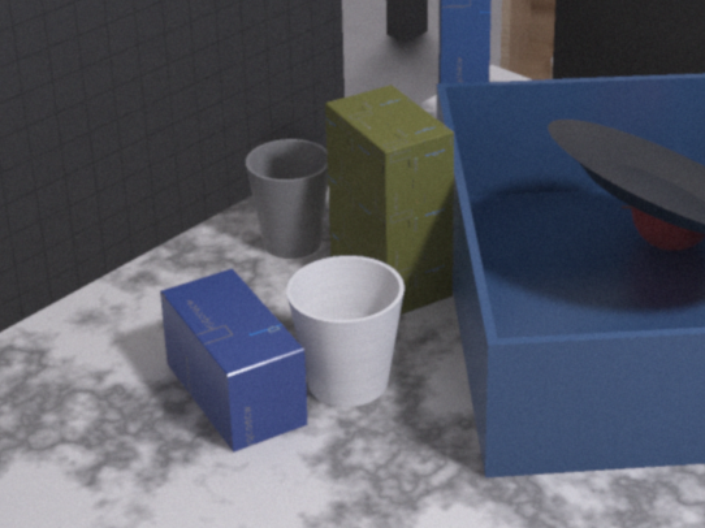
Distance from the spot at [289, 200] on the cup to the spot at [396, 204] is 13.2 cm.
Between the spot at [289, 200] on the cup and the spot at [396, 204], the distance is 13.2 cm.
